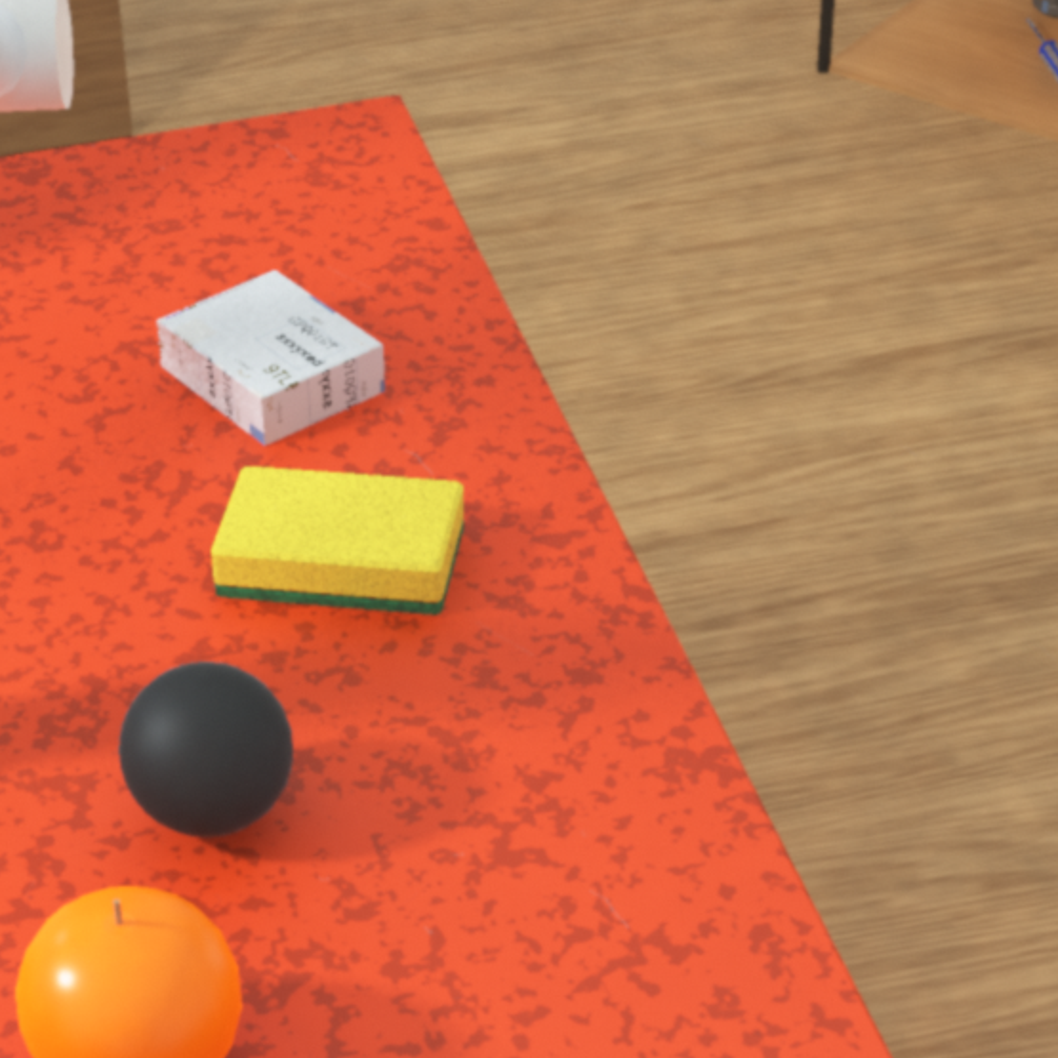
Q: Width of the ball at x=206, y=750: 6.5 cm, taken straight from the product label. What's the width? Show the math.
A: Real span ≈ 6.5 cm (your figure)
There's nothing to calculate: the width is 6.5 cm.
